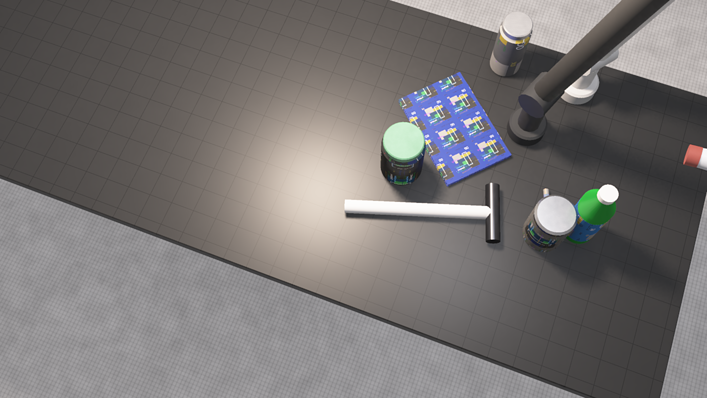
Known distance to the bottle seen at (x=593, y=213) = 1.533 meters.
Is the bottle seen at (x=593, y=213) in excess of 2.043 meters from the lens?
No.
